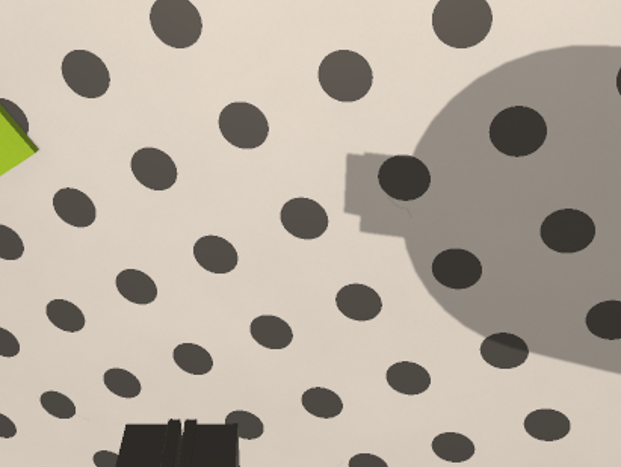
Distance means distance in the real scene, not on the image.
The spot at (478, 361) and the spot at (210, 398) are 85 mm apart.
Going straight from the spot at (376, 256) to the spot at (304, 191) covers 26 mm.
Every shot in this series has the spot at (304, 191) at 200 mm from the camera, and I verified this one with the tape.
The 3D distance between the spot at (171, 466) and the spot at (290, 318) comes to 113 mm.
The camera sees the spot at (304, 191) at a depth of 200 mm.
